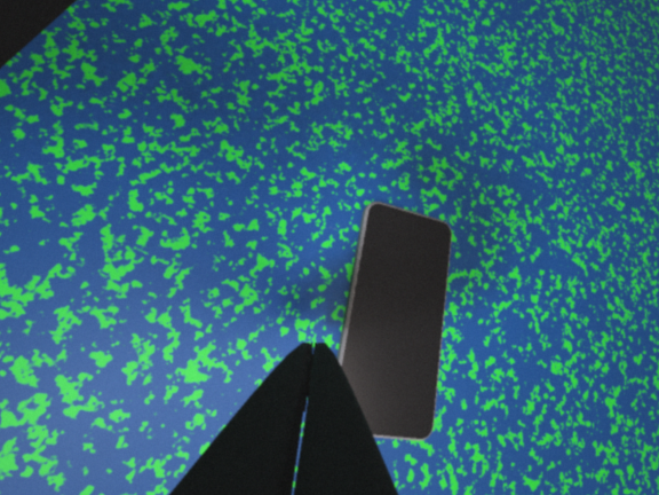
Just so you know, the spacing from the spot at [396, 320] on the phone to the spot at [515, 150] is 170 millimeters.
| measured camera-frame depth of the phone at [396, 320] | 151 millimeters. |
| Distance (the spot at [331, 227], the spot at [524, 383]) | 166 millimeters. |
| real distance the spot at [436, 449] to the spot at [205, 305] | 154 millimeters. |
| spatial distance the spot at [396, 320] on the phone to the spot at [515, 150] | 170 millimeters. |
